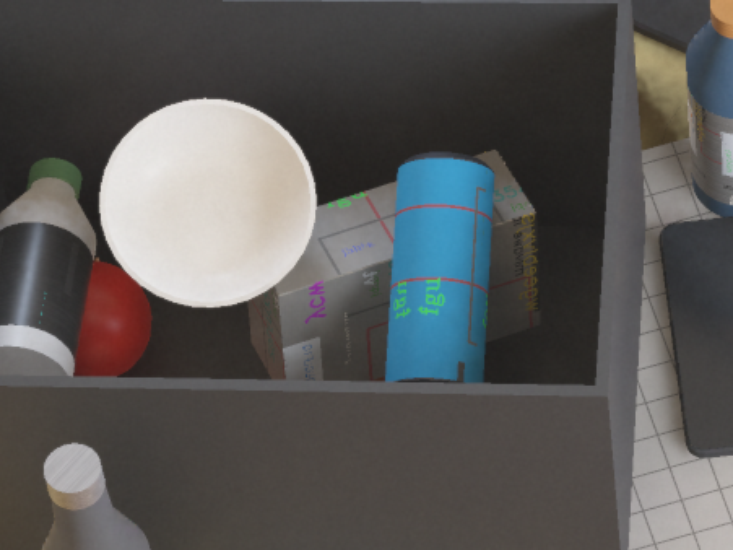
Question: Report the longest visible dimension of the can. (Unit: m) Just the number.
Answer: 0.13

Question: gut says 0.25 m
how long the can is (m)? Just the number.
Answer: 0.13

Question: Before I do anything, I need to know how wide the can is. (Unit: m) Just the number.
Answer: 0.05

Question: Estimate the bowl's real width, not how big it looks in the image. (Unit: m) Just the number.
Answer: 0.12

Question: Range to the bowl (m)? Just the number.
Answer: 2.85

